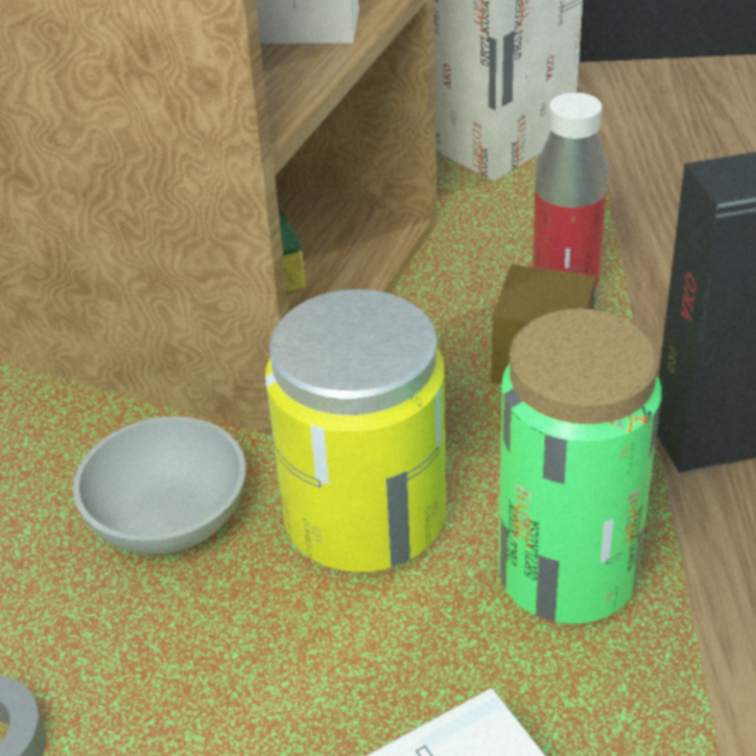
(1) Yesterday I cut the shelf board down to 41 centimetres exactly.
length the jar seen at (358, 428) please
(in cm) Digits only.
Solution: 14.3
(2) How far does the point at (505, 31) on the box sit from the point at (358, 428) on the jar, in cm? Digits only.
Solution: 38.7
